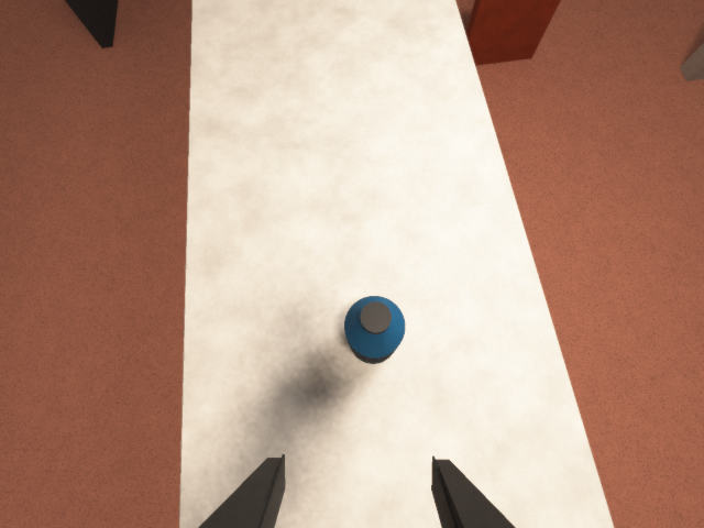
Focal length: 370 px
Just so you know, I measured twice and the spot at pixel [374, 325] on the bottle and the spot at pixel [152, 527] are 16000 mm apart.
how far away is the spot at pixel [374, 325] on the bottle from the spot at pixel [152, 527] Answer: About 1304 mm, going by the photo. Is 16000 mm a typo?
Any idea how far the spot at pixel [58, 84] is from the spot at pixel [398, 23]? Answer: 1891 mm.
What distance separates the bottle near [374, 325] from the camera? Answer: 352 mm.
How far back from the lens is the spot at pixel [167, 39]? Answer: 1846 mm.
